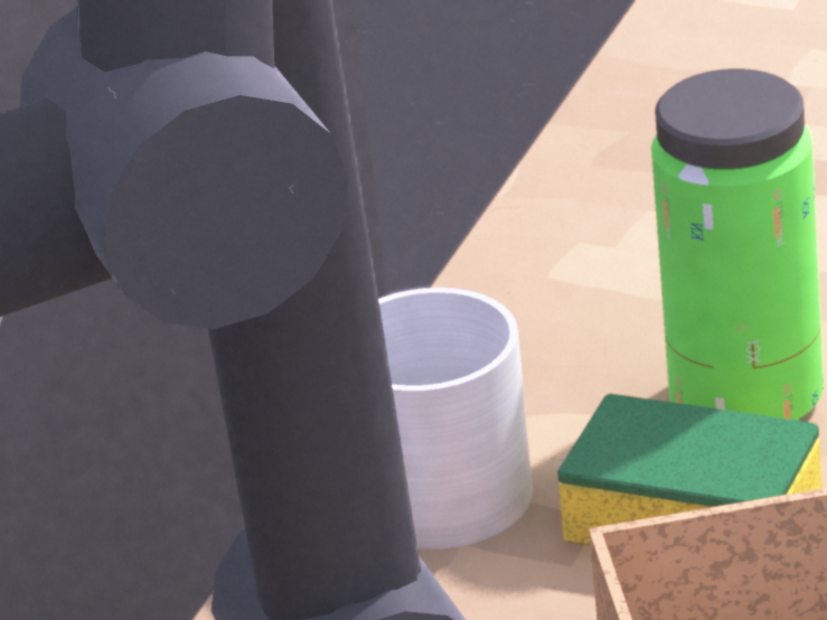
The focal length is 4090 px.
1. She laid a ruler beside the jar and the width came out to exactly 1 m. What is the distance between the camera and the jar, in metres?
It's 1.71 m away.
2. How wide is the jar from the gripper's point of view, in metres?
That 1 m doesn't fit this picture. I'd estimate 0.07 m.
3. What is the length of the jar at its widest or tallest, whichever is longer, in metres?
It measures roughly 0.15 m.
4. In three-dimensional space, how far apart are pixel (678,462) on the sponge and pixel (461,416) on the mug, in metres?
Approximately 0.09 m.
